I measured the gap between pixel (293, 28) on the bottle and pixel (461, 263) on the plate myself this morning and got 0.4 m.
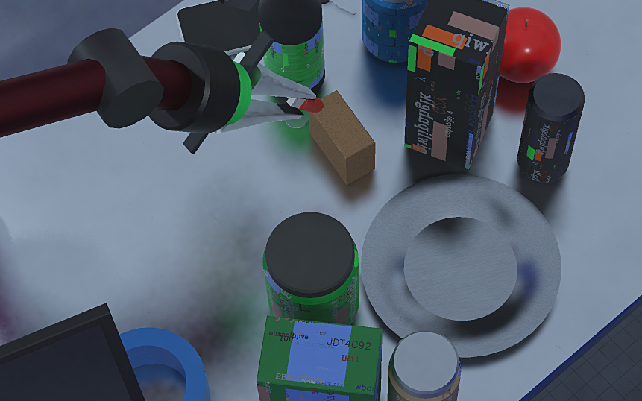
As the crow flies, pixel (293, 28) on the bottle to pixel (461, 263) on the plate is 0.4 m.
